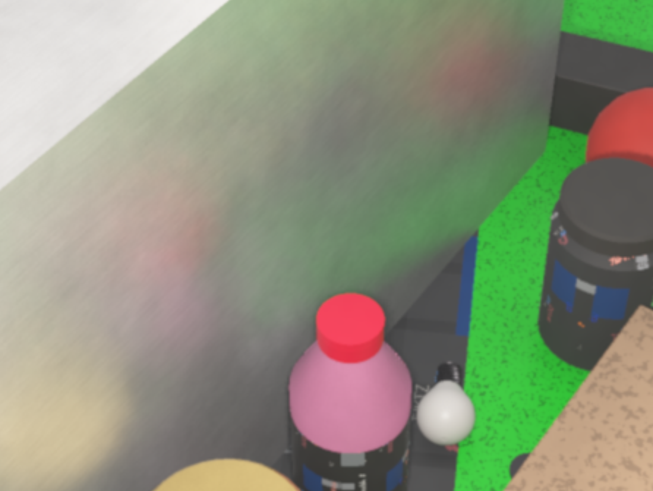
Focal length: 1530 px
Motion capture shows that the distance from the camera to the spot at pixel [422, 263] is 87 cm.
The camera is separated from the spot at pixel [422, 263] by 87 cm.
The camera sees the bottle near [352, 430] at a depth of 69.1 cm.
